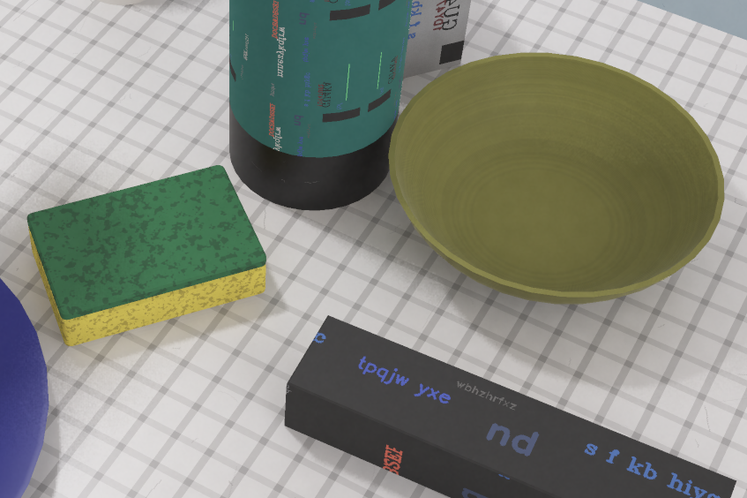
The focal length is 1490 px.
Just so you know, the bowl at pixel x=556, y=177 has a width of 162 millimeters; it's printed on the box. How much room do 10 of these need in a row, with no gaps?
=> 1620 millimeters
